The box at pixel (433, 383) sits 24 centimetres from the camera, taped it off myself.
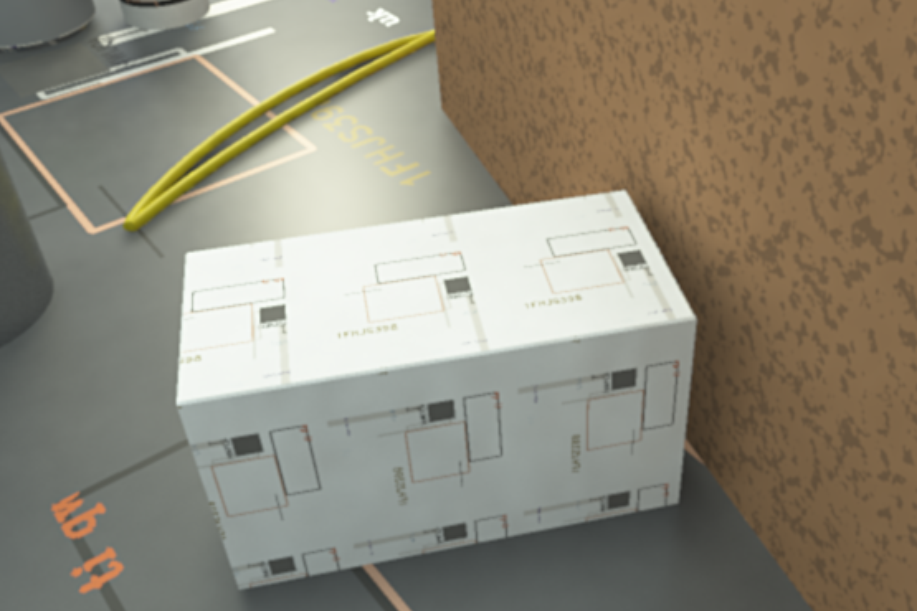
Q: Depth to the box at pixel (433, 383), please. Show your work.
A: Depth ≈ 24.0 cm (given)
No estimate is needed, so the answer is 24.0 cm.
